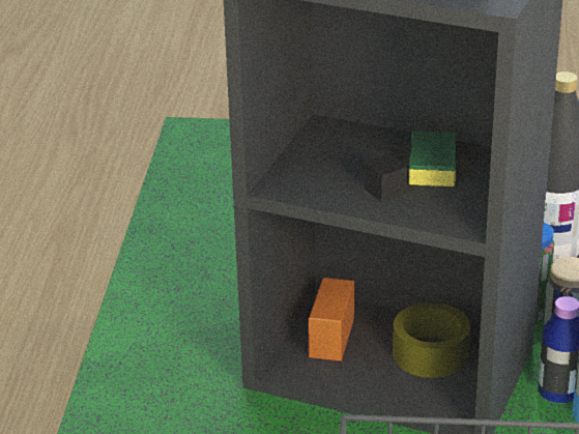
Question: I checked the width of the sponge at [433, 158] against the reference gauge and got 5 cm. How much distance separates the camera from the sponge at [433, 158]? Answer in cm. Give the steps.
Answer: Real size = 5.0 cm (as stated)
Edges: (410, 157), (455, 159)
Apparent size = sqrt((455 - 410)**2 + (159 - 157)**2) = 45 px
Focal length ~ 1560 px
Depth = focal length * real size / apparent size = 1560 * 5.0 / 45 = 173.3 cm
